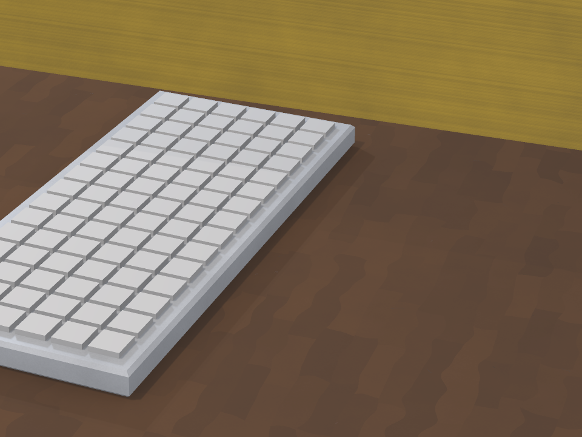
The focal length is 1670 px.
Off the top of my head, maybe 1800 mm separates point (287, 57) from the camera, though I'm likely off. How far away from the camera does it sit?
1309 mm

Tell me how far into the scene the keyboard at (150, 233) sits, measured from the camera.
859 mm

